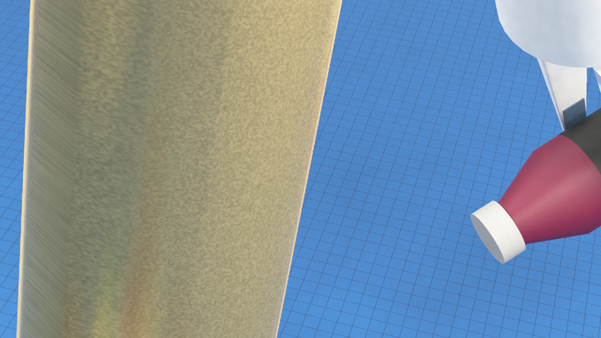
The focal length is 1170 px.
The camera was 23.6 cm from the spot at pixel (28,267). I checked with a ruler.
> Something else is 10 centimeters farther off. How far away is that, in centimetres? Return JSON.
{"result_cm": 33.6}
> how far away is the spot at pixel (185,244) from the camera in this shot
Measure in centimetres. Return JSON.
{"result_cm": 21.7}
